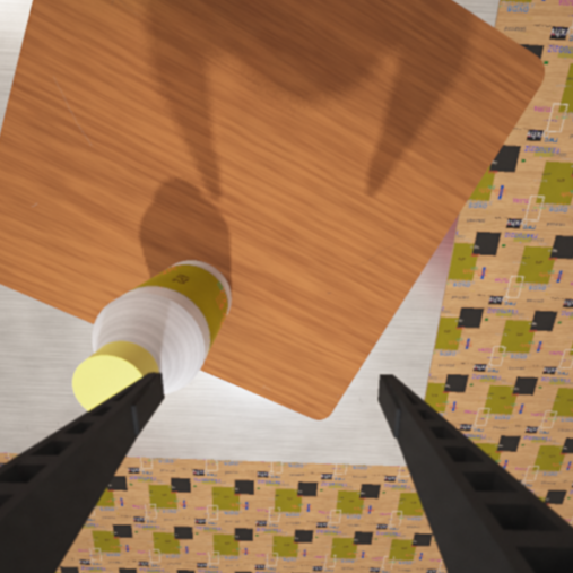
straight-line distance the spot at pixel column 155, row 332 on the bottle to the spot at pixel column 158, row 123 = 150 millimeters
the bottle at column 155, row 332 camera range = 144 millimeters
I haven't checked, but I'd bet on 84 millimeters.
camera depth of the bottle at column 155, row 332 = 144 millimeters
